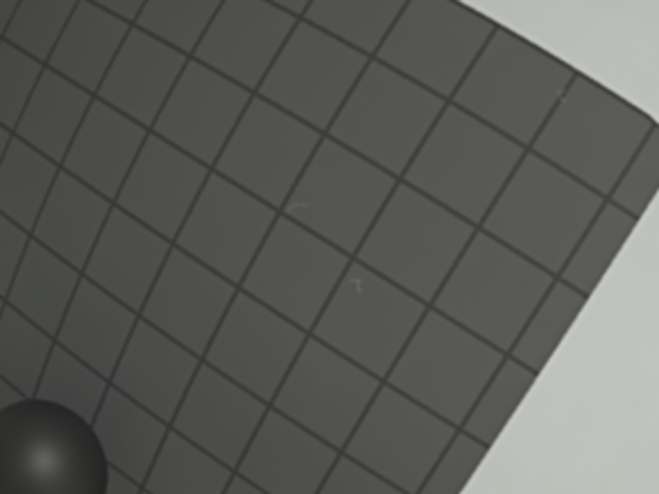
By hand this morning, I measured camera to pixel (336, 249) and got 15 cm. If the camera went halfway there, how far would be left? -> 7.5 cm.
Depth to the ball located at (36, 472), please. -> 13.9 cm.
